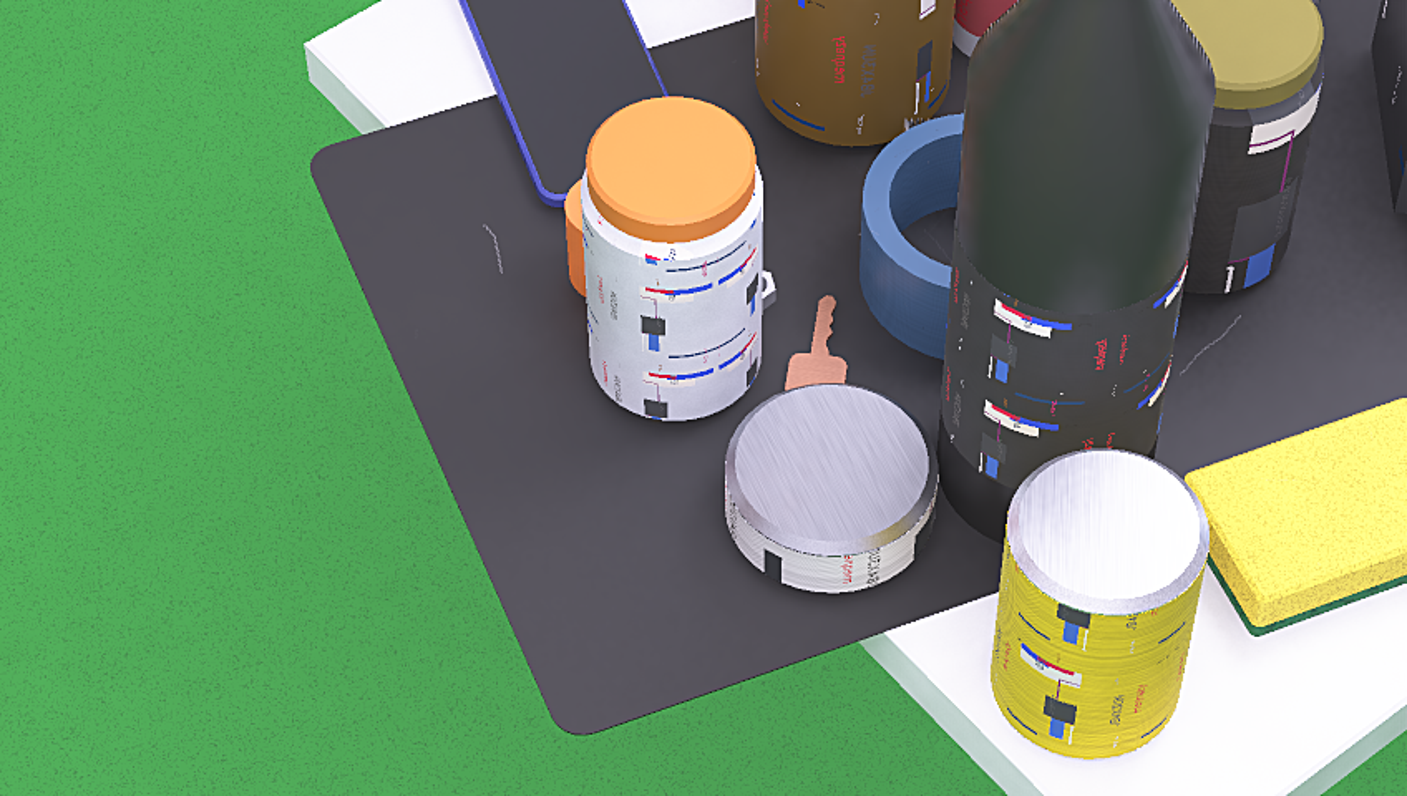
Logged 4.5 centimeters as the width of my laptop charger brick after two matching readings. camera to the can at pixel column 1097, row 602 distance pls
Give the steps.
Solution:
Real span: about 7.2 cm
Endpoints: (999, 592), (1195, 616)
Apparent span = sqrt((1195 - 999)^2 + (616 - 592)^2) = 197 px
Focal length: about 3360 px
Distance = focal length * real span / apparent span = 3360 * 7.2 / 197 = 122.8 cm
